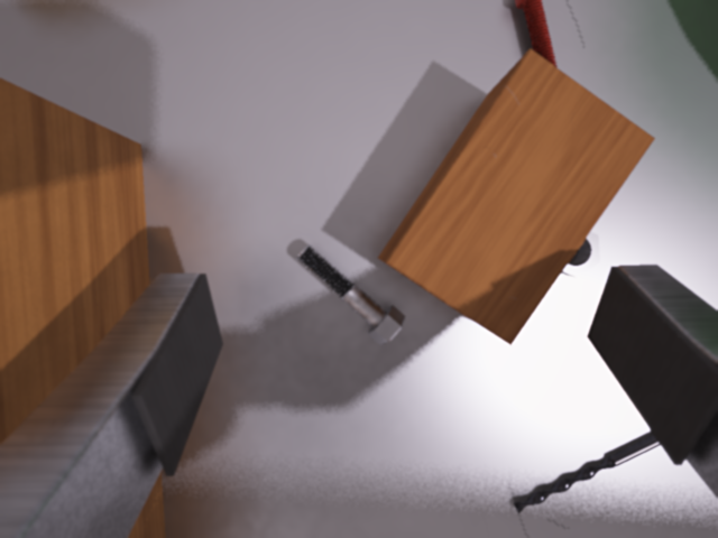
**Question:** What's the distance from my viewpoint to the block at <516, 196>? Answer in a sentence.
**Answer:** Along the camera's viewing axis, the block at <516, 196> is 9.4 cm out.

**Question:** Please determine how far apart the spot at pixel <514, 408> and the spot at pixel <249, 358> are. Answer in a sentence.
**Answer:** Going straight from the spot at pixel <514, 408> to the spot at pixel <249, 358> covers 7.9 cm.

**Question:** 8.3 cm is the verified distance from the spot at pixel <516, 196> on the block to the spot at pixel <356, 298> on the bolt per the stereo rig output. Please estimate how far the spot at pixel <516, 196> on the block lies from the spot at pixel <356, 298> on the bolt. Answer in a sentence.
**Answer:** A string stretched from the spot at pixel <516, 196> on the block to the spot at pixel <356, 298> on the bolt would measure 8.3 cm.

